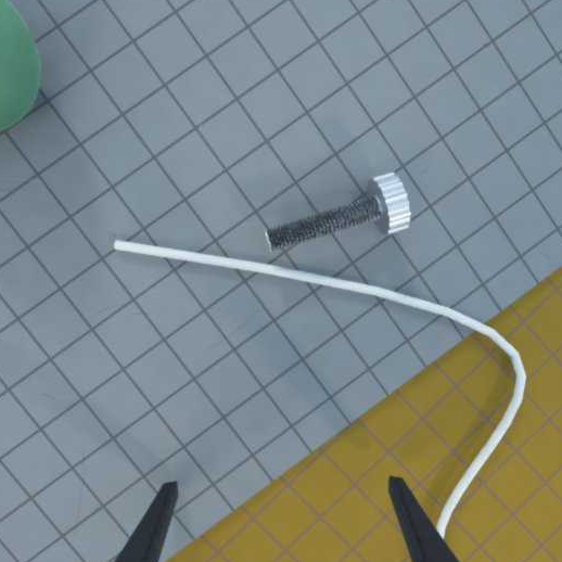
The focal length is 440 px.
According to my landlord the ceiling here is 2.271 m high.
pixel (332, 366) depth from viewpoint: 0.154 m
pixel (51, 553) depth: 0.15 m
